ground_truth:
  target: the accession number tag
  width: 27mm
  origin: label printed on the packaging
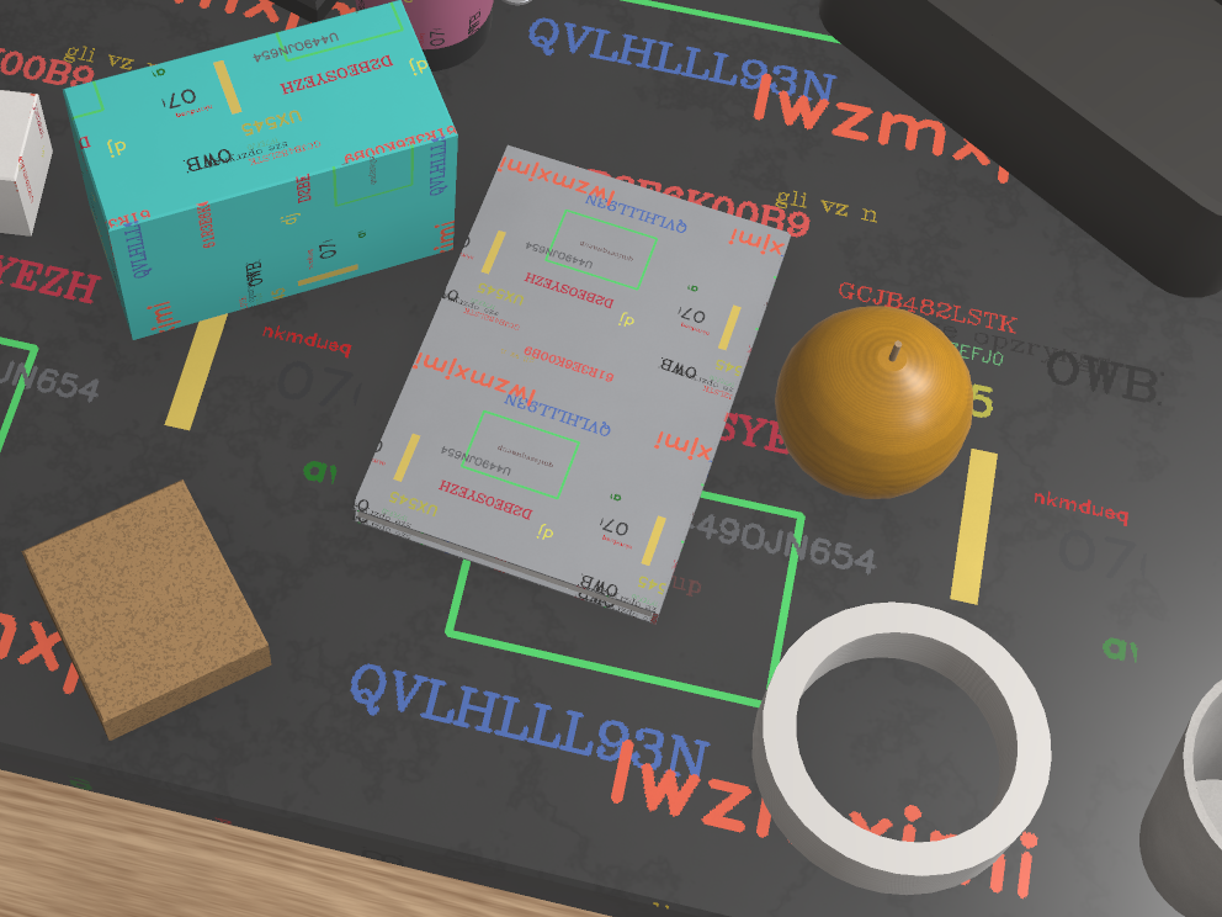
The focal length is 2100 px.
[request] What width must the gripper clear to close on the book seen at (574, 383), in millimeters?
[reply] 118mm
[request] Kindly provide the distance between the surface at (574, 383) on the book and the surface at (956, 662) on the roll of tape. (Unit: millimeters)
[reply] 174mm
